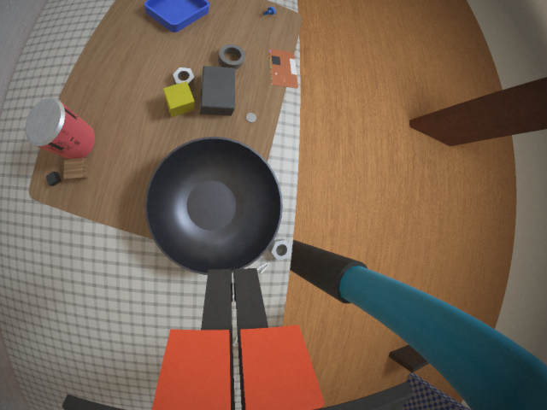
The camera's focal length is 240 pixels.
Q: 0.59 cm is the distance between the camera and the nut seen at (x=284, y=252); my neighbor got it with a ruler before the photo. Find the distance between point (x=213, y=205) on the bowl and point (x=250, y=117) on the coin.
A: 16.4 cm.
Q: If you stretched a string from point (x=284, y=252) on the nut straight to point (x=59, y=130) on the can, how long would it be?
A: 38.7 cm.
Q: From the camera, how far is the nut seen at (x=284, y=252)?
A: That 0.59 cm doesn't fit this picture. I'd estimate 41.5 cm.
